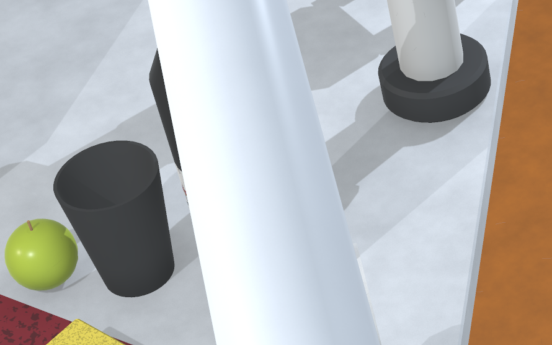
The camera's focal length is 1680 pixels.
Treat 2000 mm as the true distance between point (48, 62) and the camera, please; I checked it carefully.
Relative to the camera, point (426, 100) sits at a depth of 1742 mm.
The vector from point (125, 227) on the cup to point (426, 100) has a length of 361 mm.
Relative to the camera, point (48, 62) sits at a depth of 2000 mm.
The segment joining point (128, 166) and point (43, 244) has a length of 113 mm.
